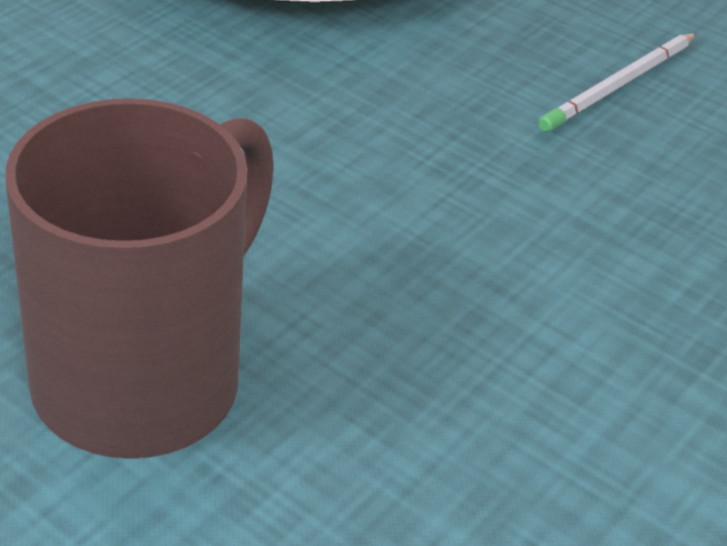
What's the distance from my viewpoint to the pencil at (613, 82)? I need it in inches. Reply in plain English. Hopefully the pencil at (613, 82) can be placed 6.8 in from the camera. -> In camera coordinates, the pencil at (613, 82) has a depth of 24.5 in.
